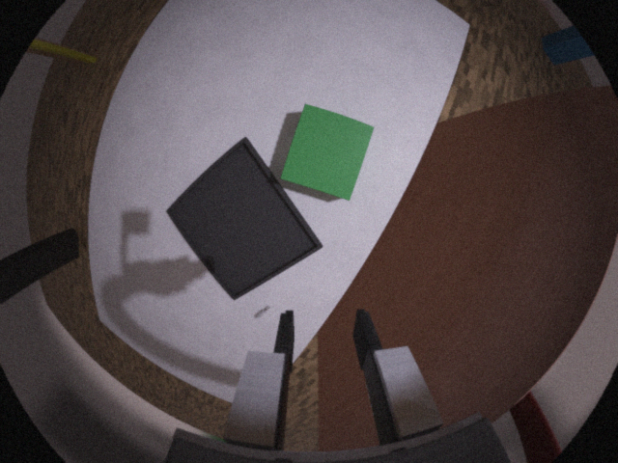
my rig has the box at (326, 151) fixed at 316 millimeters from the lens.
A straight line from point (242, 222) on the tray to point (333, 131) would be 237 millimeters long.
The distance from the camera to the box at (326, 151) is 316 millimeters.
